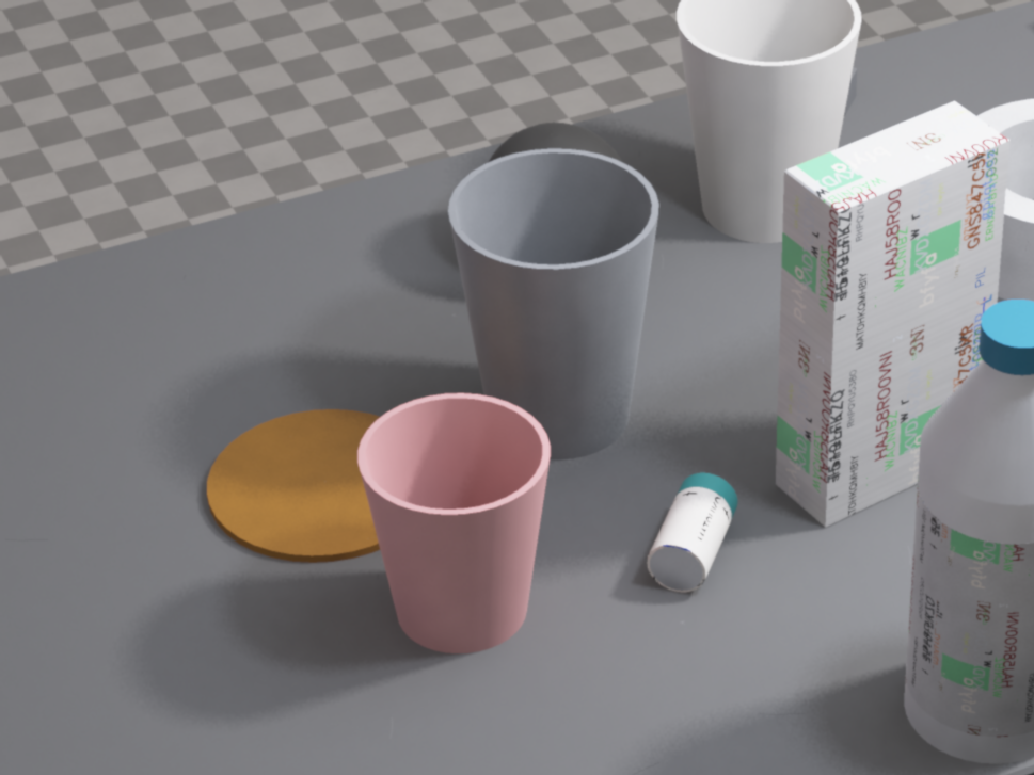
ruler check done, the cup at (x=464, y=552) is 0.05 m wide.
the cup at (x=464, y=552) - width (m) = 0.05
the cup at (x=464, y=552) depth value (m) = 0.97
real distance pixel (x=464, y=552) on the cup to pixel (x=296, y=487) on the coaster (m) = 0.11
